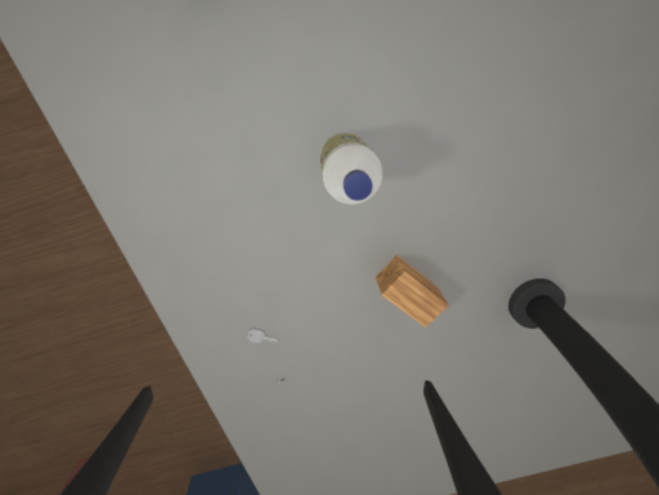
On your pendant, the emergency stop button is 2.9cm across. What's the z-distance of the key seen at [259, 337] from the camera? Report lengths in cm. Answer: I'd say 66.6cm.
